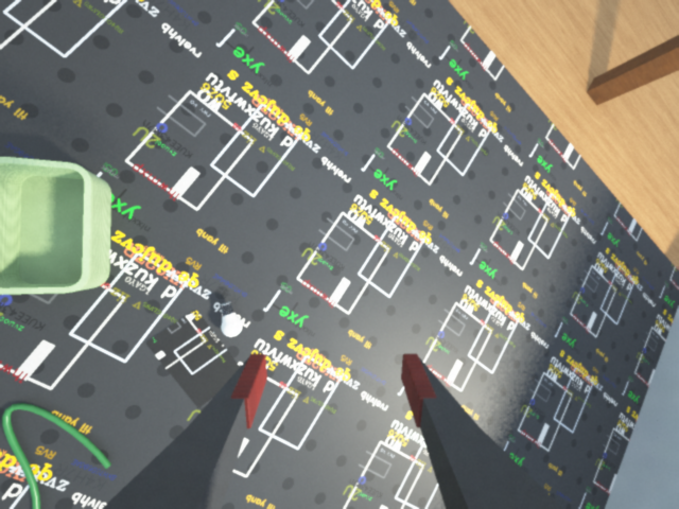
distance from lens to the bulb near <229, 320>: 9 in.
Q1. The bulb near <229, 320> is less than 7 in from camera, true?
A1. no

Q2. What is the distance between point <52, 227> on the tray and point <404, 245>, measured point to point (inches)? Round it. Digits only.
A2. 11

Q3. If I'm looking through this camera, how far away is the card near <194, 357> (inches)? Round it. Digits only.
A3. 9

